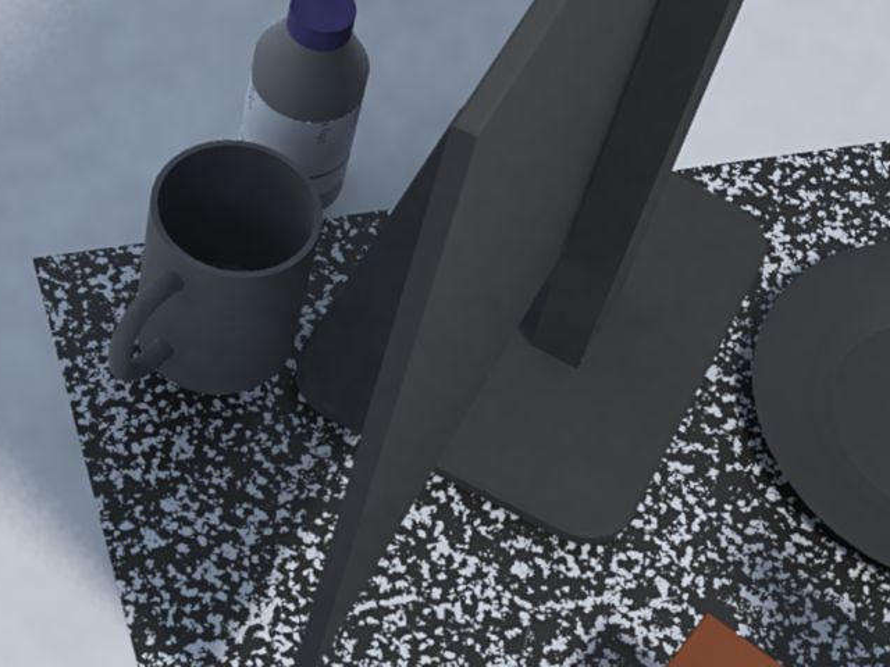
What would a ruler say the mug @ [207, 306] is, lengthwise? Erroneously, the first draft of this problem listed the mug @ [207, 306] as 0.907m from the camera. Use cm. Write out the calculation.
Distance from the camera ≈ 103.3 cm
Edge pixels: (190, 387), (256, 143)
Span in the image = √((256 − 190)² + (387 − 143)²) = 253 px
Focal length ≈ 2330 px
Physical span = distance from the camera × span in the image / focal length = 103.3 × 253 / 2330 = 11.2 cm
